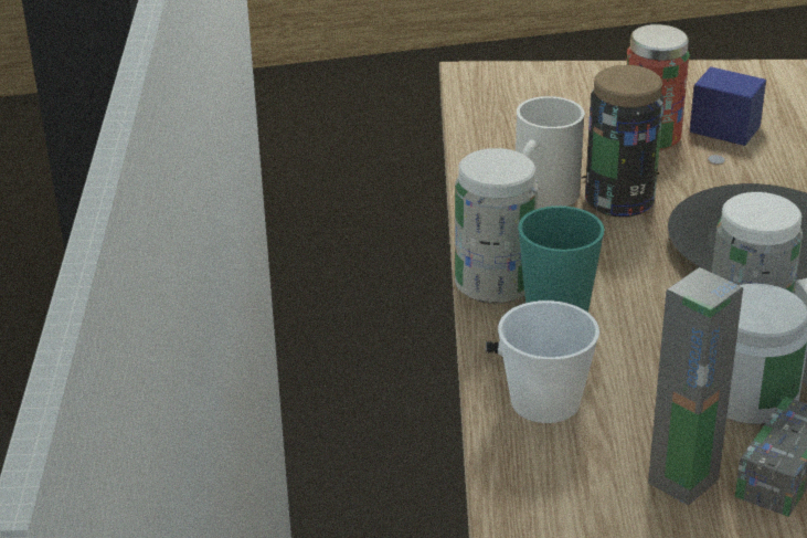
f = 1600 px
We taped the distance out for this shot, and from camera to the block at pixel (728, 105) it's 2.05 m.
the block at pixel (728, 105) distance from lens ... 2.05 m.
